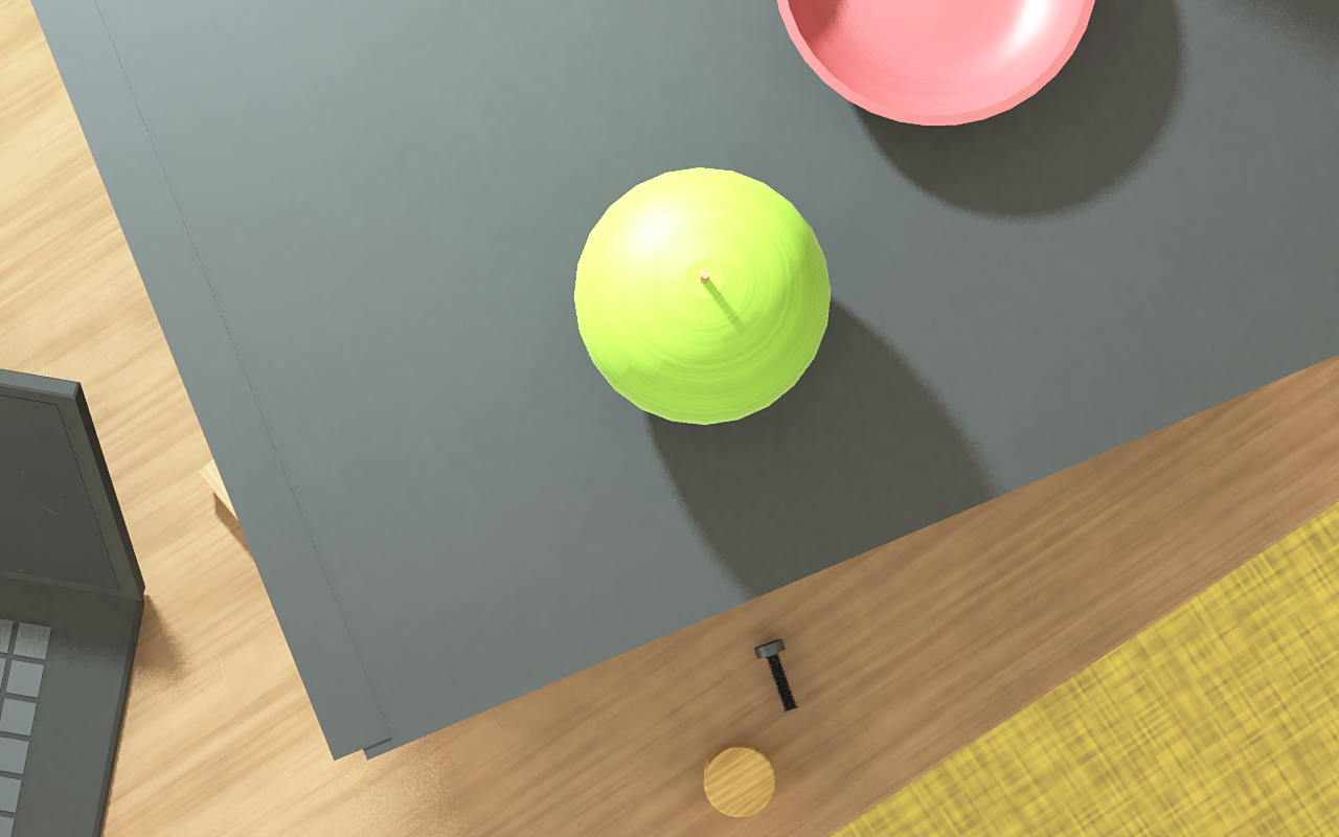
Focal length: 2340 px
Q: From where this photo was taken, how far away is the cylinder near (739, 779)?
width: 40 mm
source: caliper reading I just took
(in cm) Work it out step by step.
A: True size = 4.0 cm (given)
Opposite edges: (703, 779), (774, 779)
Apparent size = 774 - 703 = 71 px
Depth = focal length * true size / apparent size = 2340 * 4.0 / 71 = 131.8 cm
